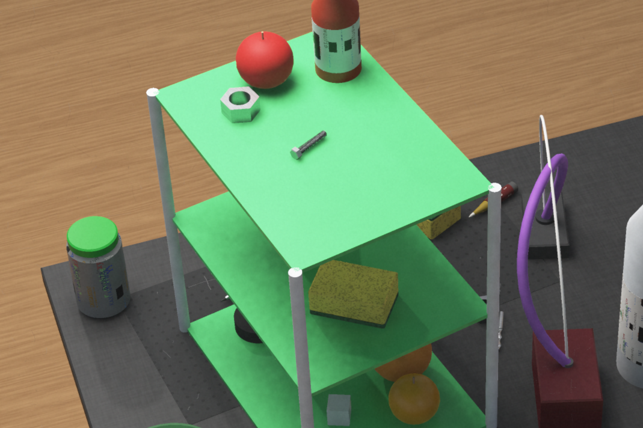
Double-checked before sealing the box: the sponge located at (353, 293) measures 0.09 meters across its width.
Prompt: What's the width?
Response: 0.09 meters

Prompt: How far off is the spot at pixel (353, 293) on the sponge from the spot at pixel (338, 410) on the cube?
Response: about 0.28 meters

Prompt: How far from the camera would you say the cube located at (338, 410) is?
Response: about 3.29 meters

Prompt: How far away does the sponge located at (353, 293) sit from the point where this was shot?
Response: about 3.1 meters

